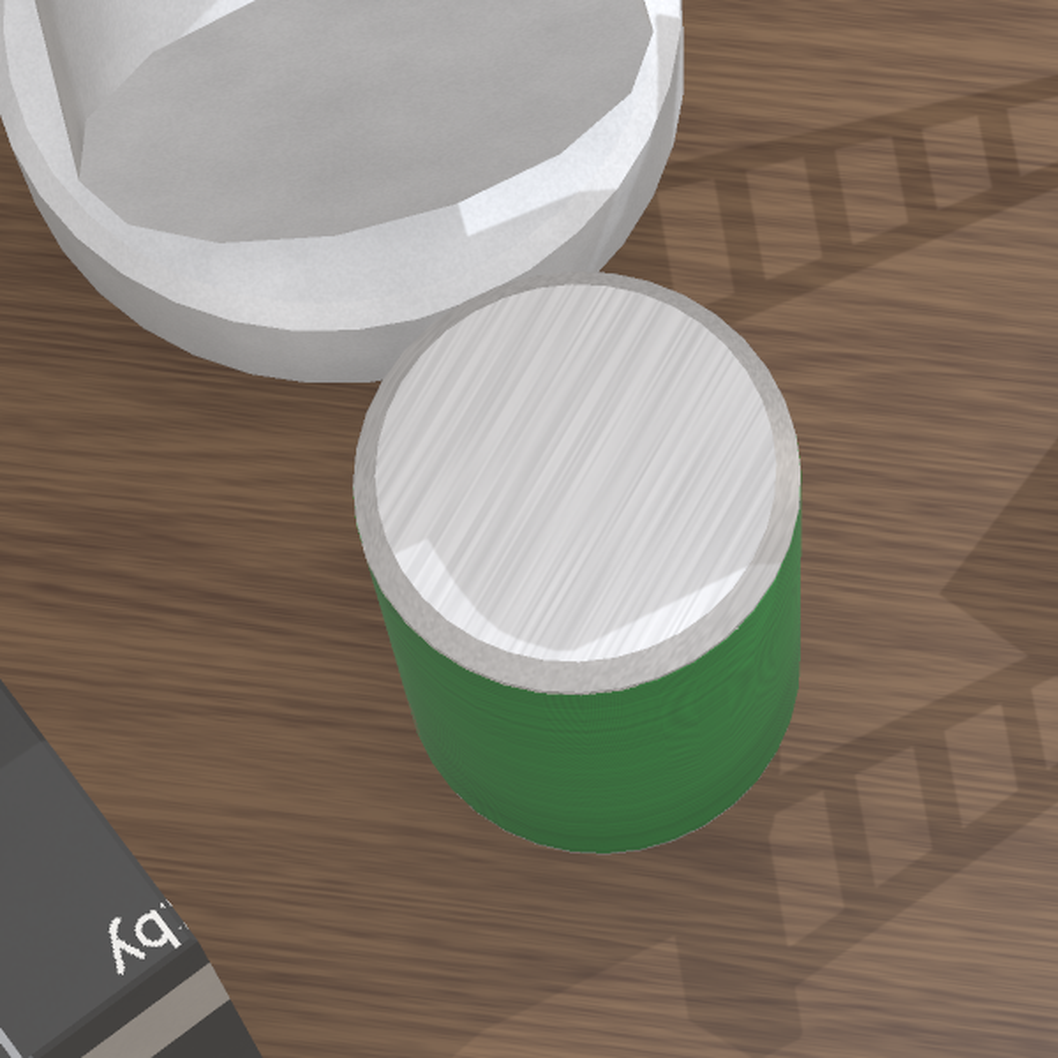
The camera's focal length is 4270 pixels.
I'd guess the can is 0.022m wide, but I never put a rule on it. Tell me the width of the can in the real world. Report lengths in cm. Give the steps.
Distance from the camera ≈ 70.5 cm
Endpoints: (385, 620), (799, 502)
Size in pixels = √((799 - 385)² + (620 - 502)²) = 430 px
True size = distance from the camera × size in pixels / focal length = 70.5 × 430 / 4270 = 7.1 cm
